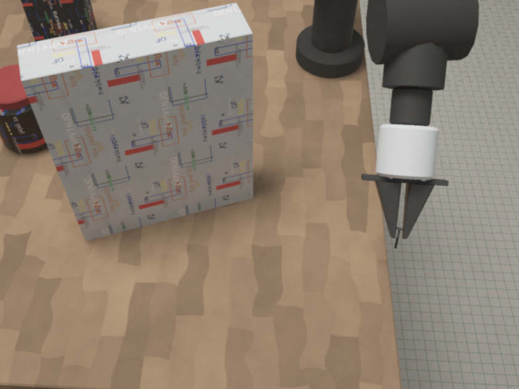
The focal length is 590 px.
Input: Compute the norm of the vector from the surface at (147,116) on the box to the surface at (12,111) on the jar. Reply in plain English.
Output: Estimated: 26.3 centimetres.
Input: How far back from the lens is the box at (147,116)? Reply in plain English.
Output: The box at (147,116) sits about 63.1 centimetres away.
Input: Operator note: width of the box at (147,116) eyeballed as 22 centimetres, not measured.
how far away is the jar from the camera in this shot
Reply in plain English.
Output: The jar sits about 79 centimetres away.
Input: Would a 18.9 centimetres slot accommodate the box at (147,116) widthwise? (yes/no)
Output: no
